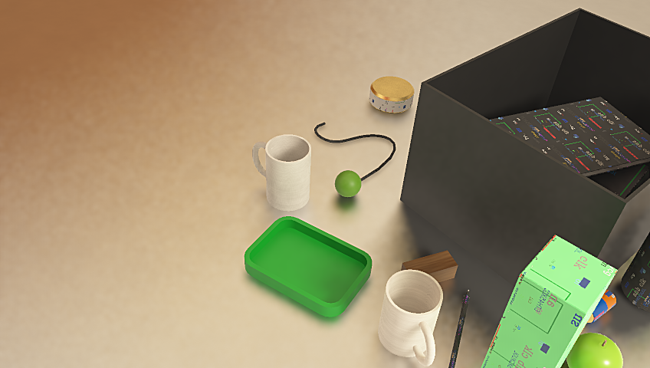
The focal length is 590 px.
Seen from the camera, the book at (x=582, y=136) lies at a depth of 878 millimeters.
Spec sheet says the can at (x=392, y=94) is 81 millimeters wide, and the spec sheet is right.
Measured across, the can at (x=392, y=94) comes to 81 millimeters.
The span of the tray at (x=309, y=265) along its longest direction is 164 millimeters.
